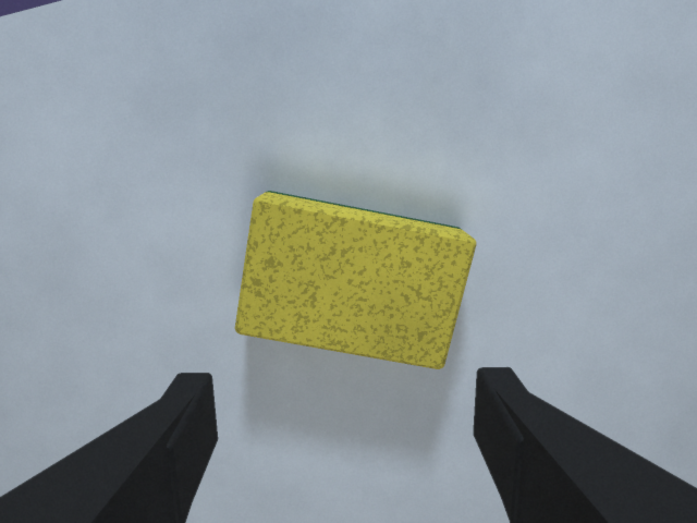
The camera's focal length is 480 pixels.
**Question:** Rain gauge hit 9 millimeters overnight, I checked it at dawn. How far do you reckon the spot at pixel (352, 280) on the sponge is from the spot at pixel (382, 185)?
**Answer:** Roughly 53 millimeters.

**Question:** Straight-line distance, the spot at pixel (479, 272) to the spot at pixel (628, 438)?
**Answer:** Just about 136 millimeters.

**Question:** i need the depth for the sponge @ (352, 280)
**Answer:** 222 millimeters.

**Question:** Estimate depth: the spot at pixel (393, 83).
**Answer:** I'd estimate 230 millimeters.

